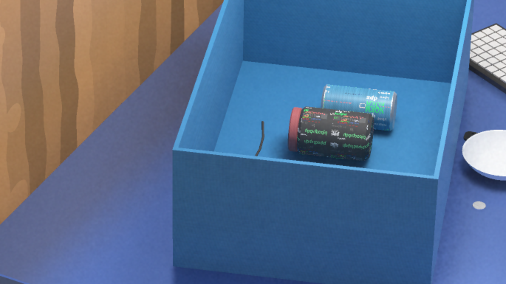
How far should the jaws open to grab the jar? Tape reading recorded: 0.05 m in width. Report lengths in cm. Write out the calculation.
Real size ≈ 5.0 cm (as stated)
No estimate is needed, so the answer is 5.0 cm.
